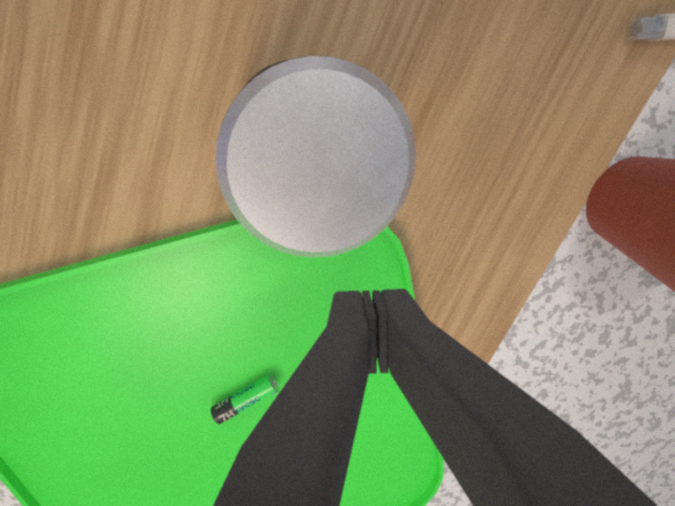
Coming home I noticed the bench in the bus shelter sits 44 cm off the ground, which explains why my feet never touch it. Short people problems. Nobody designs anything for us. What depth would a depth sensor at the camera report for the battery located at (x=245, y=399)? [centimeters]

~30.8 cm

